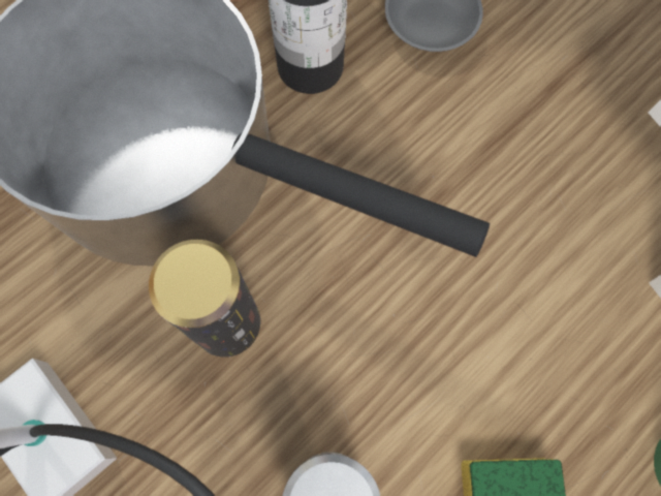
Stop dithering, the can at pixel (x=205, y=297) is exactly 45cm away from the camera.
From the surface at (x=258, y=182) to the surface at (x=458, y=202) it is 21cm.
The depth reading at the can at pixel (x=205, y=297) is 45cm.
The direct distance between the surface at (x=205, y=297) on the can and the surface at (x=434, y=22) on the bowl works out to 45.1cm.
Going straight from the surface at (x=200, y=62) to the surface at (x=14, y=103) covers 19.7cm.
